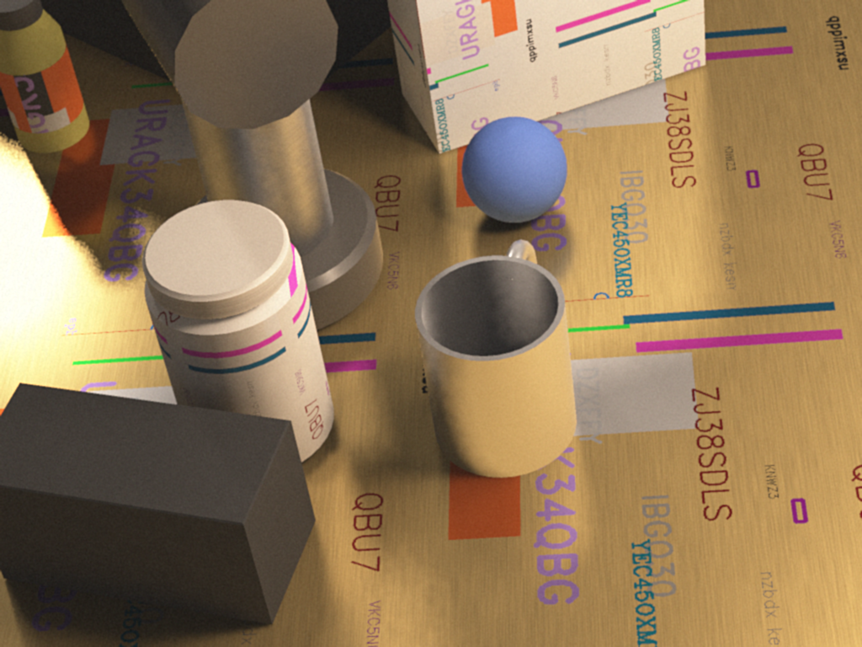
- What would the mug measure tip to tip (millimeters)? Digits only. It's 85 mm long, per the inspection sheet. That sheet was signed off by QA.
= 85
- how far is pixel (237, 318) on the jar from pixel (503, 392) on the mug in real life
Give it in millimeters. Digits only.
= 102
